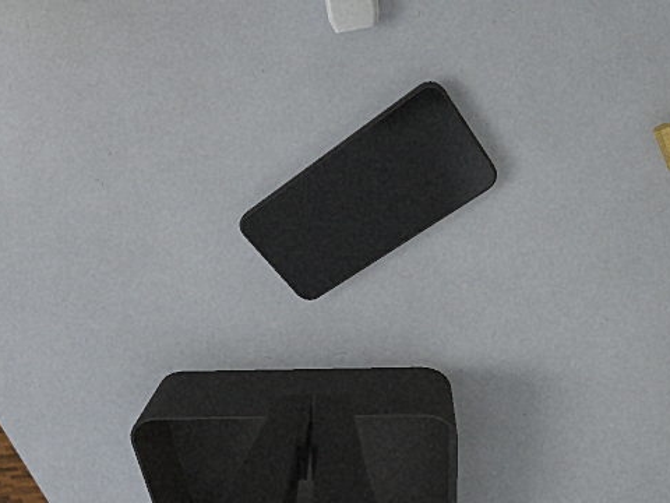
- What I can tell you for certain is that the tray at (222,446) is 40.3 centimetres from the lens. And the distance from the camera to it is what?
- It's 40.3 centimetres, as stated.
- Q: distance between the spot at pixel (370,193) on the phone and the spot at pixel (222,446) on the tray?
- I get 23.4 centimetres.
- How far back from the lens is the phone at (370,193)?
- It's 29.6 centimetres away.
